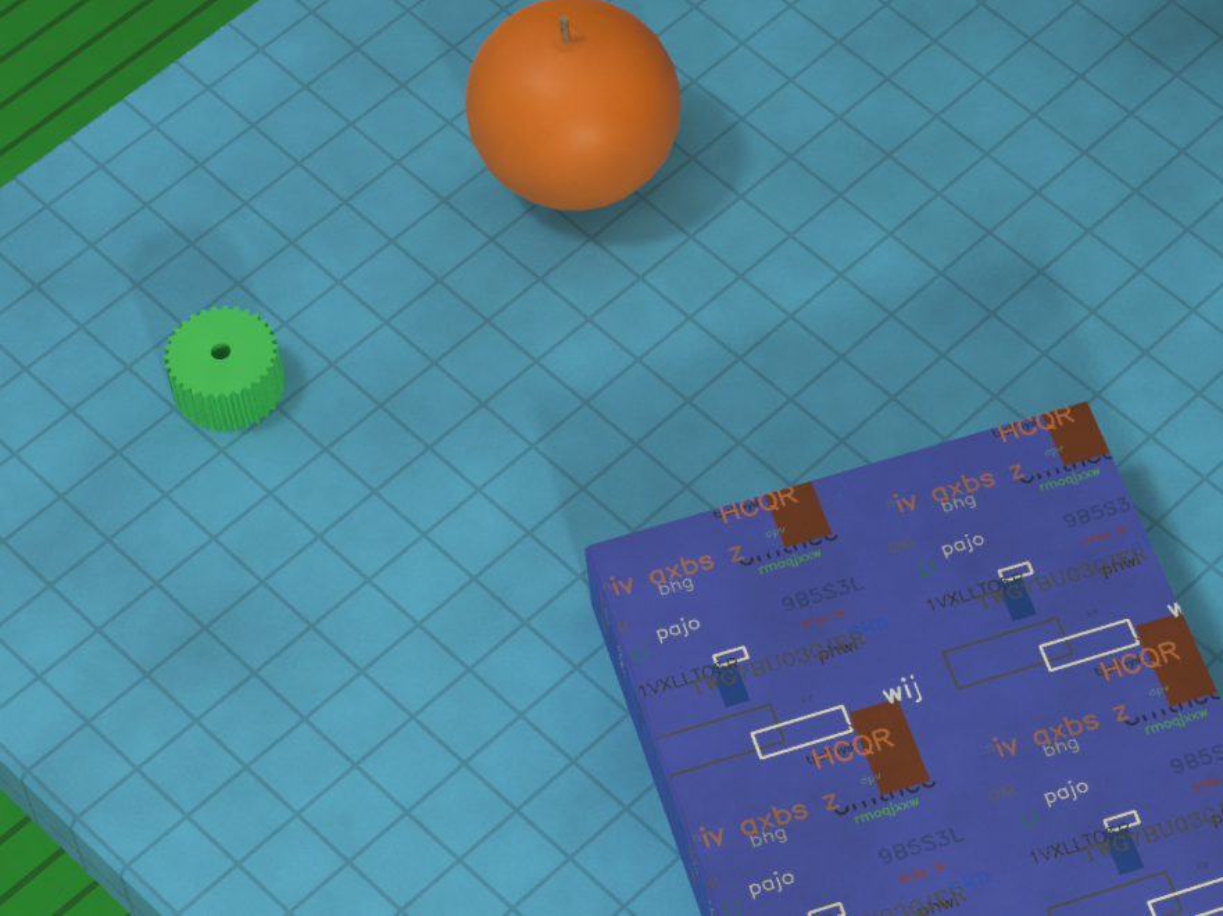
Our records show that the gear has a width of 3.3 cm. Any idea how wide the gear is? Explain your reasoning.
Actual size ≈ 3.3 cm (your figure)
There's nothing to calculate: the width is 3.3 cm.
